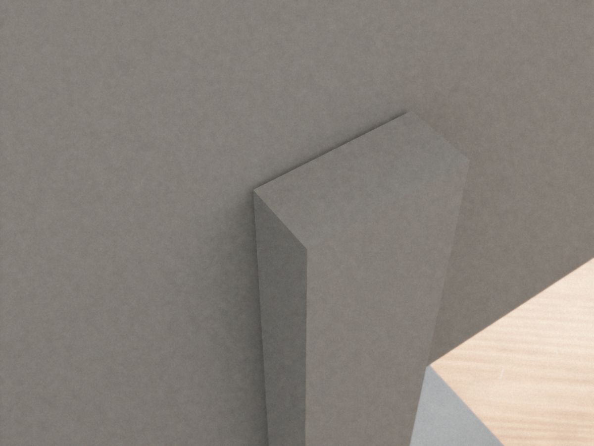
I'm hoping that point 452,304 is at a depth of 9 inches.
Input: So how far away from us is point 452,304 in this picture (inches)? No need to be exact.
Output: 14 inches
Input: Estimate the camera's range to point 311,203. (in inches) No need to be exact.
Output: 9 inches
